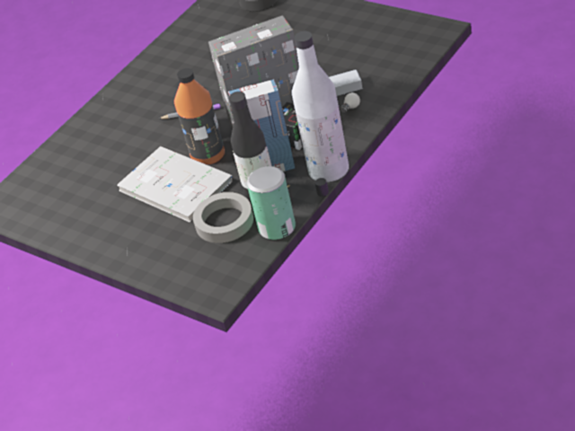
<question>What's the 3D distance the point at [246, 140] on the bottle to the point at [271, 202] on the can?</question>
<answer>Measured point to point, the point at [246, 140] on the bottle and the point at [271, 202] on the can are 0.12 m apart.</answer>
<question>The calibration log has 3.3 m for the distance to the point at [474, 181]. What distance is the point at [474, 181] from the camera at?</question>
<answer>The distance between the lens and the point at [474, 181] is 3.3 m.</answer>
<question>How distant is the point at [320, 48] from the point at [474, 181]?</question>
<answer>Taking depth into account, the point at [474, 181] and the point at [320, 48] are 0.95 m apart.</answer>
